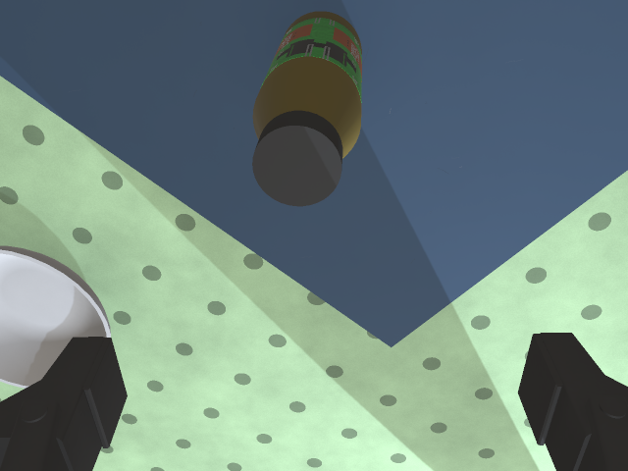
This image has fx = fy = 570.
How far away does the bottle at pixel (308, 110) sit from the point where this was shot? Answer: 198 millimeters
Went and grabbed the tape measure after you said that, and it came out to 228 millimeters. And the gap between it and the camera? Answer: 228 millimeters
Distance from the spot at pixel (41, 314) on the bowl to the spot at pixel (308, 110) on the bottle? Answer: 360 millimeters
